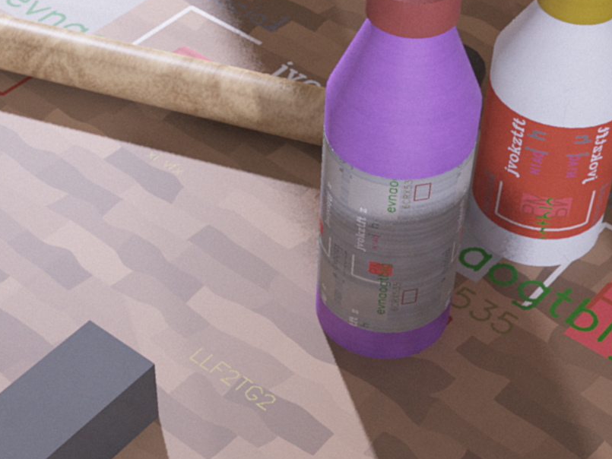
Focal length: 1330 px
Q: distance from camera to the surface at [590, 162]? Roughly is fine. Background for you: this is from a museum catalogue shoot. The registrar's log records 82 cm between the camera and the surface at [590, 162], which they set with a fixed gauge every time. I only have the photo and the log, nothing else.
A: 82 cm
